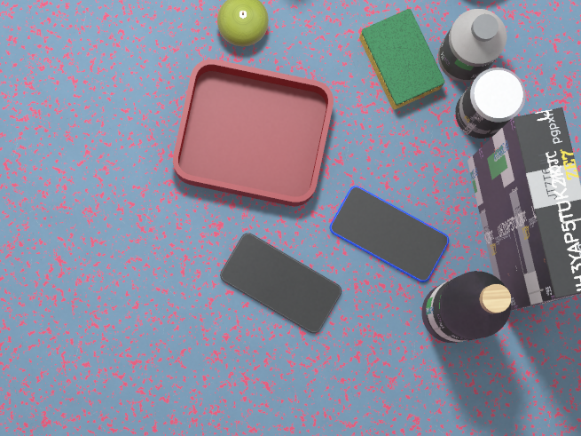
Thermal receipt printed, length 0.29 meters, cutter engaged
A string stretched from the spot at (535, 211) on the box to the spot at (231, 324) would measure 0.45 meters.
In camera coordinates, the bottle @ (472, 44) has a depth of 1.7 meters.
